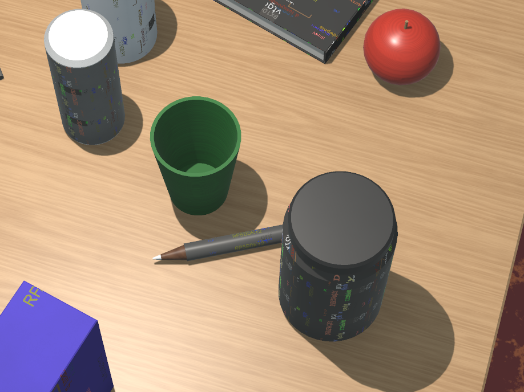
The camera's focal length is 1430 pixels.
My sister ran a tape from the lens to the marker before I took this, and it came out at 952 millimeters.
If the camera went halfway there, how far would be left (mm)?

476 millimeters.

